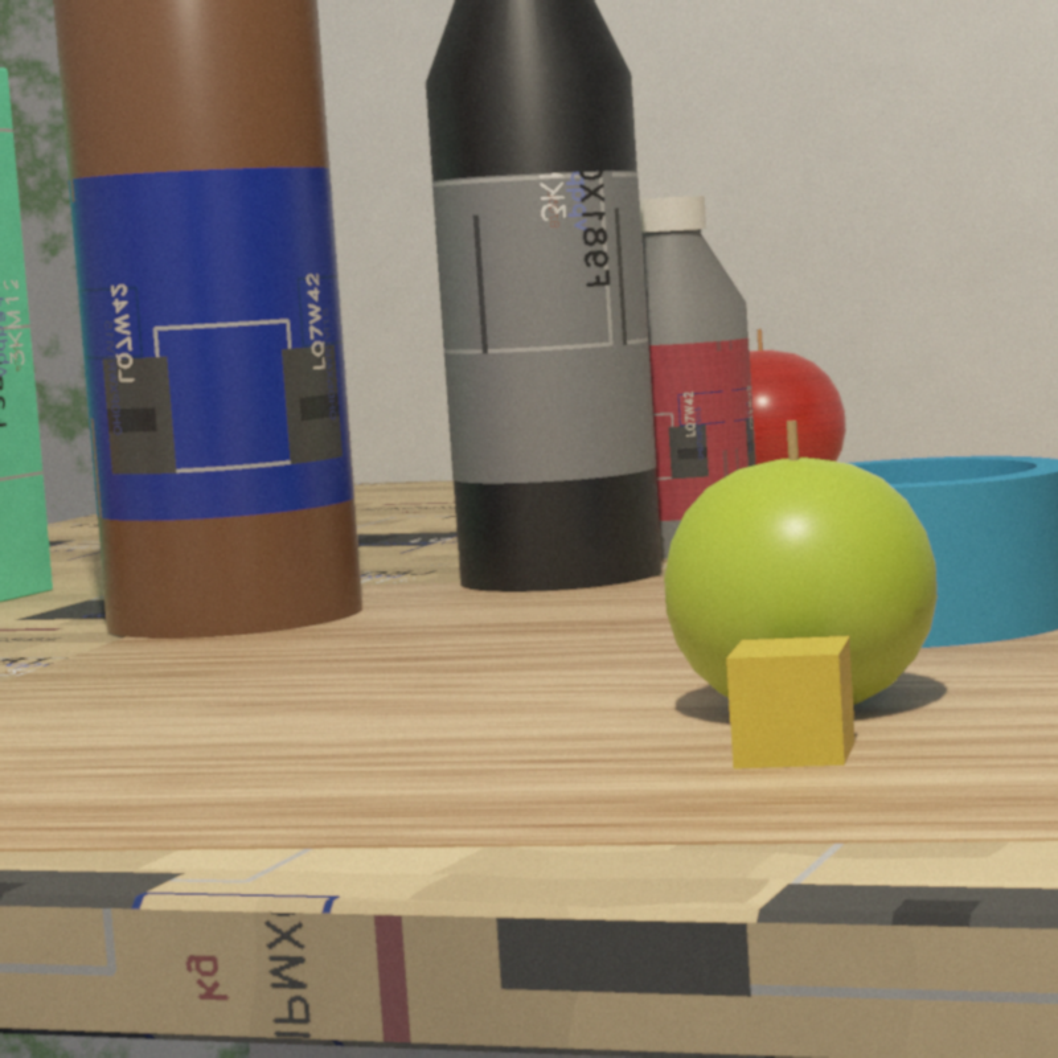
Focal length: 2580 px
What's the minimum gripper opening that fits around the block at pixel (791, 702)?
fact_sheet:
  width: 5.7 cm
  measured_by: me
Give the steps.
Real span = 5.7 cm (as stated)
No estimate is needed, so the answer is 5.7 cm.
